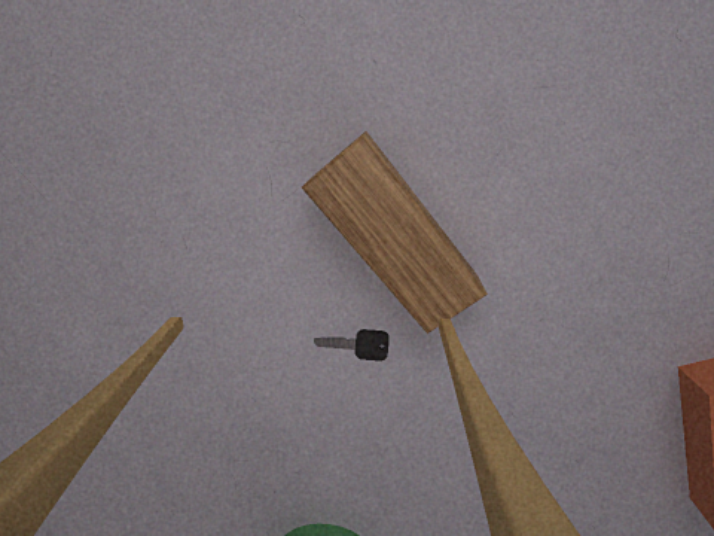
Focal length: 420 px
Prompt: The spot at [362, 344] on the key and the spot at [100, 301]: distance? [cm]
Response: 18.4 cm.

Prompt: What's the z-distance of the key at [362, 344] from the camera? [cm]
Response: 29.3 cm.

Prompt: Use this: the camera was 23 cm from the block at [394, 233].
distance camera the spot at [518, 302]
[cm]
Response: 27.4 cm.

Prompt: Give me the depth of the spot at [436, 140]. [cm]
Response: 23.9 cm.

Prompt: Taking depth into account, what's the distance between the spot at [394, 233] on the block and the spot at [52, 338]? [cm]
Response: 26.3 cm.

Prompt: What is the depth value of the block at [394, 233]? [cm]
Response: 23 cm.

